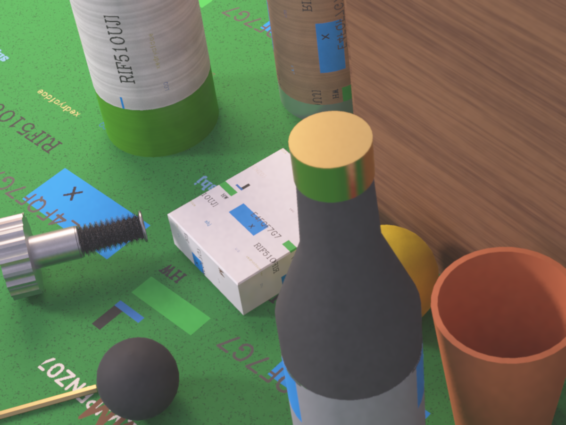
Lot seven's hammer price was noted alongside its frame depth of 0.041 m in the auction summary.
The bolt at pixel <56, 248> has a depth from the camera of 0.69 m.
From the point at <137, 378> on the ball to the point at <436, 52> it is 0.218 m.
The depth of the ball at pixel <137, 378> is 0.609 m.
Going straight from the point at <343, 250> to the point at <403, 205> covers 0.233 m.
